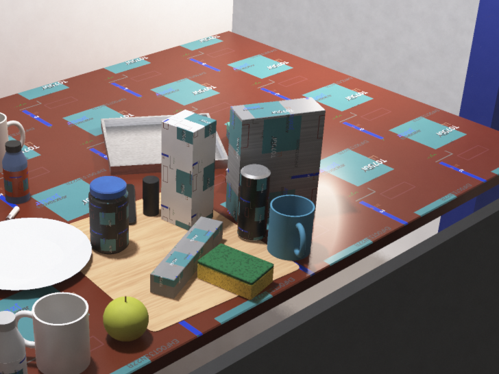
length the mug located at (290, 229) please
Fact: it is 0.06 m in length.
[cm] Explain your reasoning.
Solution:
Actual size = 6.0 cm (given)
So the length is 6.0 cm.
